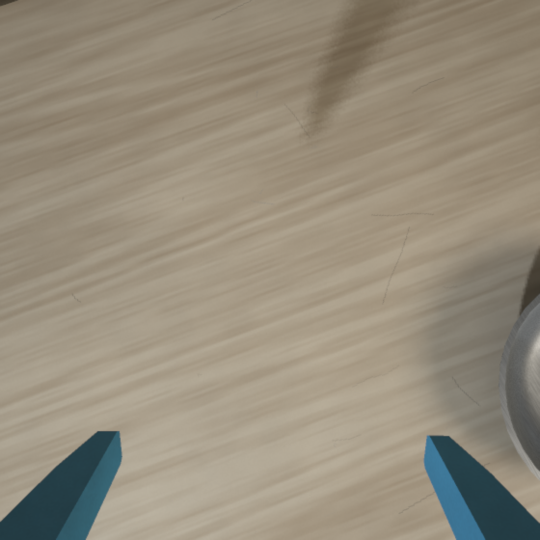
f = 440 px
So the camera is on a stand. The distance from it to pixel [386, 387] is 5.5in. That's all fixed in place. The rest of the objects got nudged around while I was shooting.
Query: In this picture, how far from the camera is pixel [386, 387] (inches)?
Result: 5.5in
